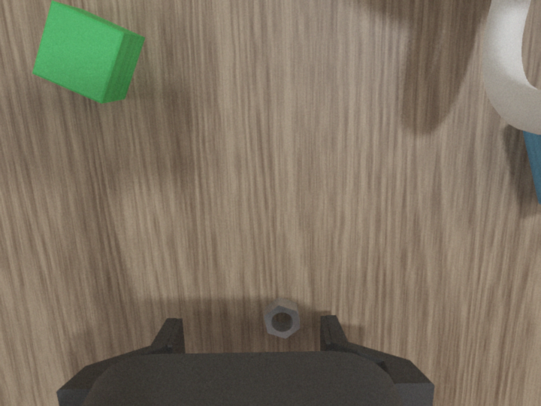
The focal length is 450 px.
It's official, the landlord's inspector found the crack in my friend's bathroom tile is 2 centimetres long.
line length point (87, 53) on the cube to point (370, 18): 8.9 centimetres
